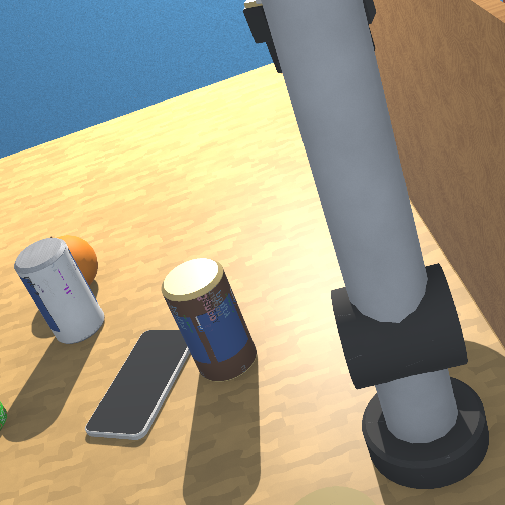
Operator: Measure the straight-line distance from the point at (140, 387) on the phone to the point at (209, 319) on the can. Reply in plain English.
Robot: In the real scene, the point at (140, 387) on the phone and the point at (209, 319) on the can are separated by 135mm, point to point.
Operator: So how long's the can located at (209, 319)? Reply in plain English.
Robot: The longest visible dimension of the can located at (209, 319) is 132mm.
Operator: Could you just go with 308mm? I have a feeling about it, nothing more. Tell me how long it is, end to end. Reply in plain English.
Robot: The longest visible dimension of the can located at (209, 319) is 132mm.
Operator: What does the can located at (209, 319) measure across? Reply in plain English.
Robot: For the can located at (209, 319), the width is 64mm.
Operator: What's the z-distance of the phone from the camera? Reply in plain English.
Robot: The scene depth at the phone is 825mm.
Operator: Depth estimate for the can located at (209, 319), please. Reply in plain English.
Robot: The distance between the lens and the can located at (209, 319) is 751mm.
